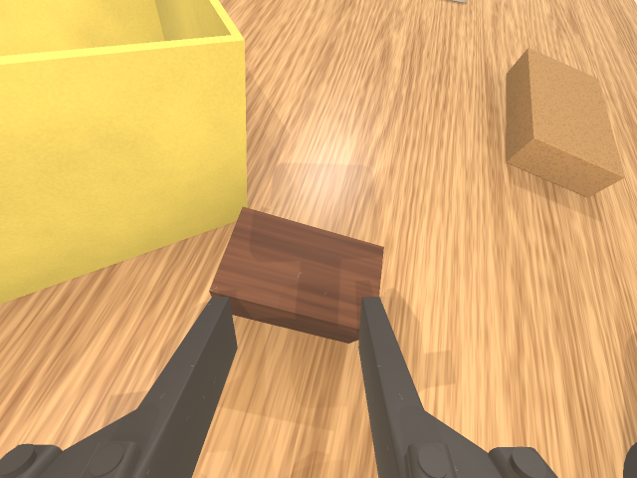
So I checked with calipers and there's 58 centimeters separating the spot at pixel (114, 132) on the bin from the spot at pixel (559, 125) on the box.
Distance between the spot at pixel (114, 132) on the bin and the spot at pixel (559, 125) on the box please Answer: 58 centimeters
